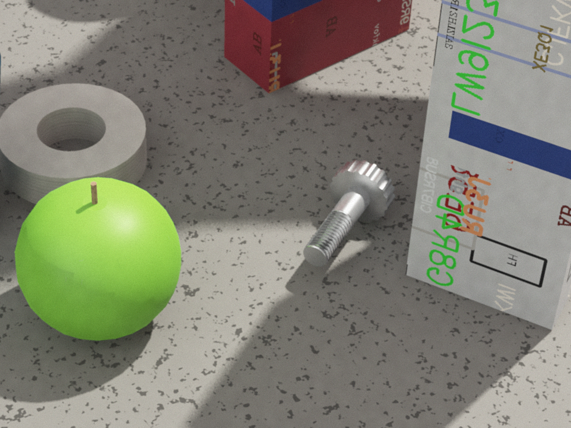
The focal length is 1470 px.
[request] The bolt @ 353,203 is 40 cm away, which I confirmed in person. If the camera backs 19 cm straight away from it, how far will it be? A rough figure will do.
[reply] Going by the figure you gave, it's 59 cm.
